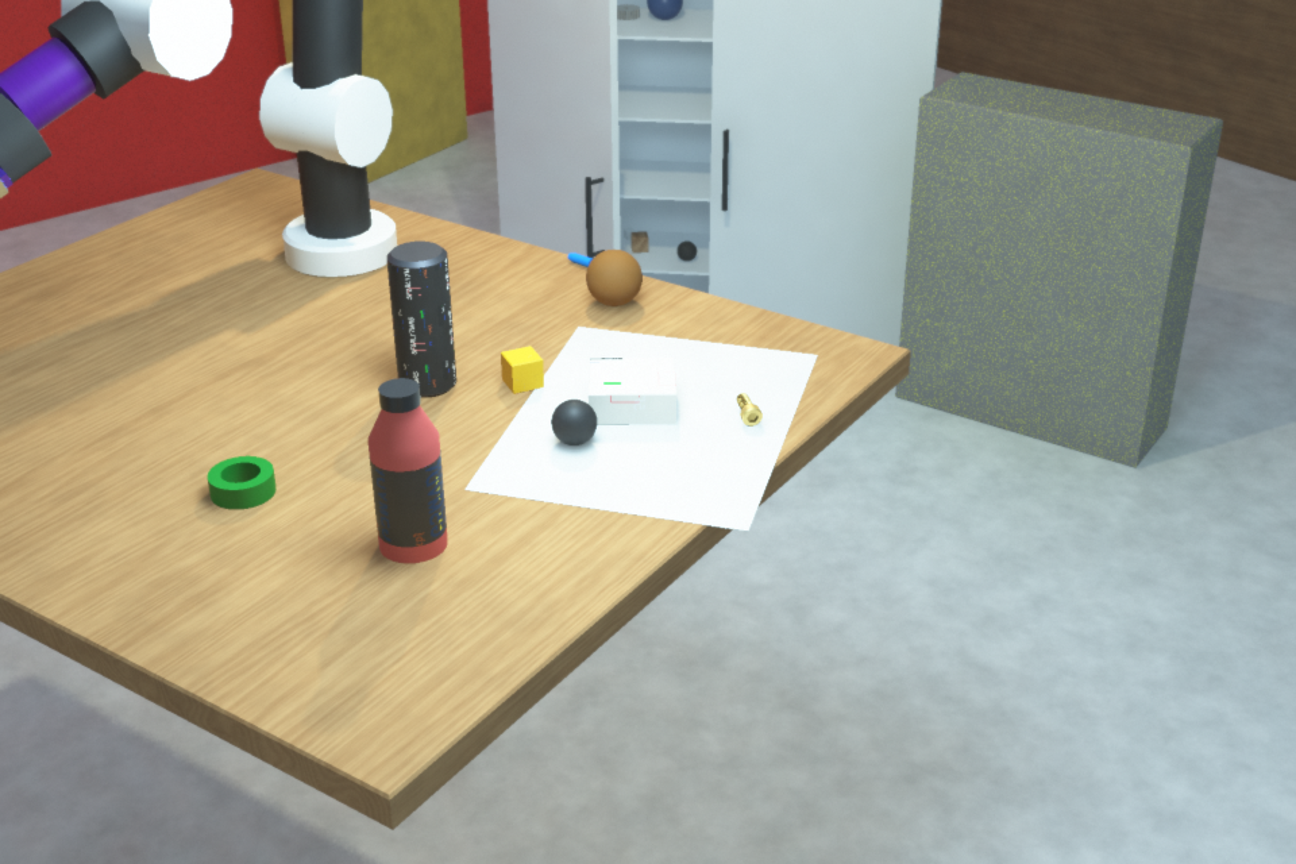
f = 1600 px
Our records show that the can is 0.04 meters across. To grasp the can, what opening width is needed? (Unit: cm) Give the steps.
Actual span ≈ 4.0 cm (your figure)
So the width is 4.0 cm.
